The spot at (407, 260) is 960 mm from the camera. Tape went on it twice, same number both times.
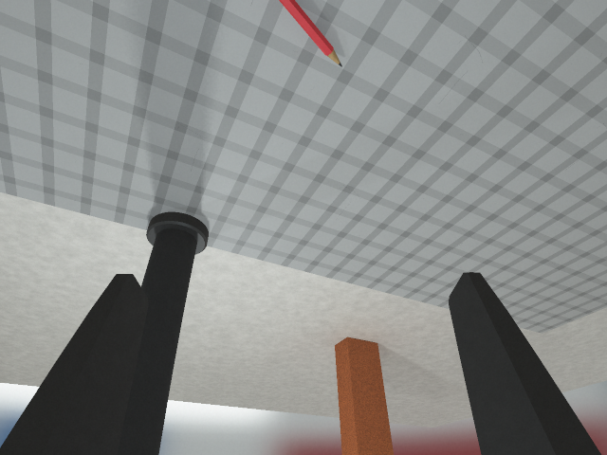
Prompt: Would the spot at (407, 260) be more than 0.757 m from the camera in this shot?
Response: yes

